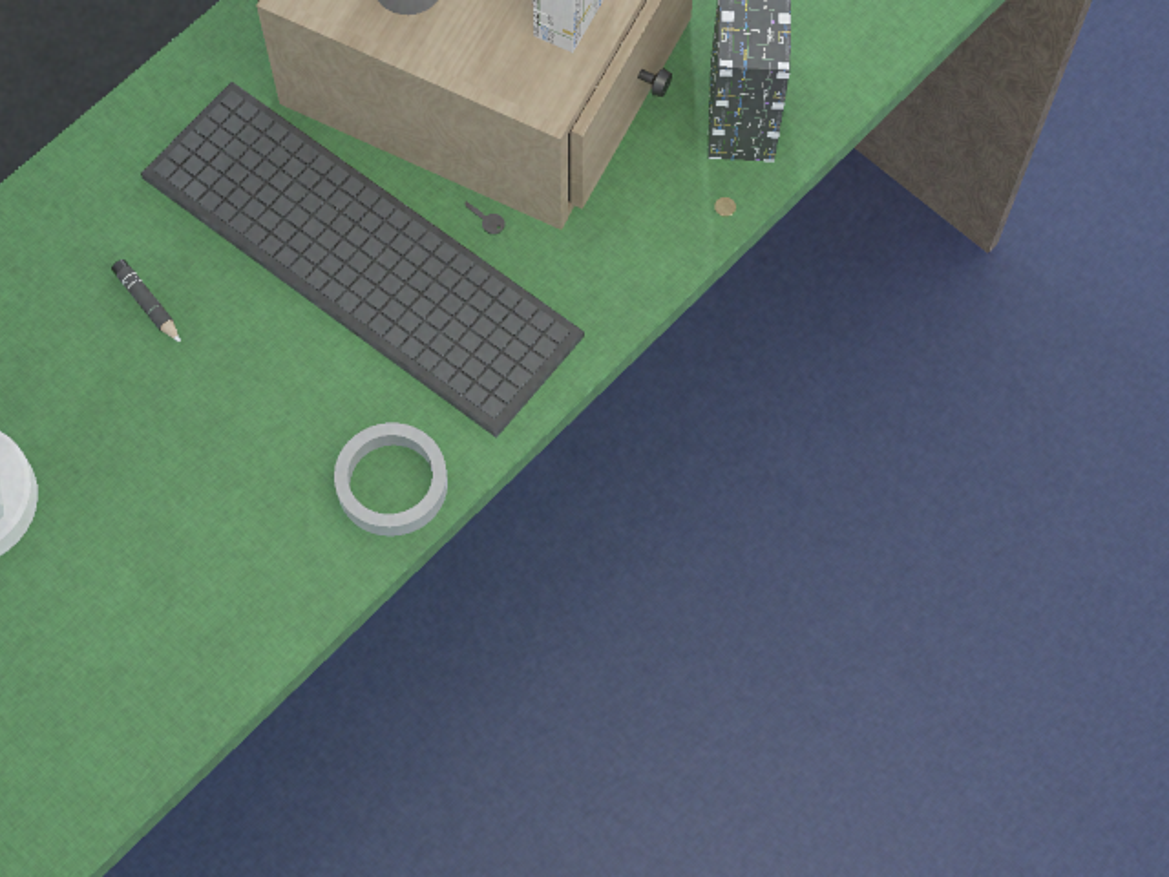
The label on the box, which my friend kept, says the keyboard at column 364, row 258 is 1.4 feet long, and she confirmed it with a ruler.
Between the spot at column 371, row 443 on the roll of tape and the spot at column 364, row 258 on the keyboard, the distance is 0.6 feet.
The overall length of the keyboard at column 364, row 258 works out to 1.4 feet.
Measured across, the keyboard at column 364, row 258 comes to 0.4 feet.
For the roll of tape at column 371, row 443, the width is 0.3 feet.
